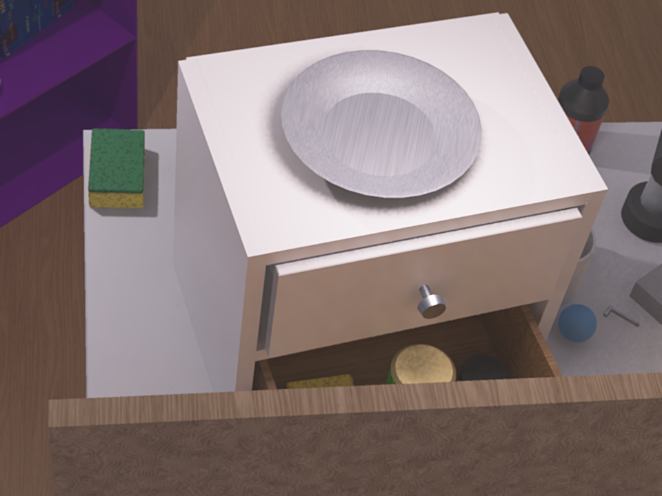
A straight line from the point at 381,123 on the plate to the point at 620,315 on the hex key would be 1.5 feet long.
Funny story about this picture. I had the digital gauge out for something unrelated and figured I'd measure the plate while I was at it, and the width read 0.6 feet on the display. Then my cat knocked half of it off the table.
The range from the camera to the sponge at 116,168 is 5.1 feet.
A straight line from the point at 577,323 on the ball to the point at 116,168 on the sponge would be 1.8 feet long.
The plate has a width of 0.6 feet.
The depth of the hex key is 5.1 feet.
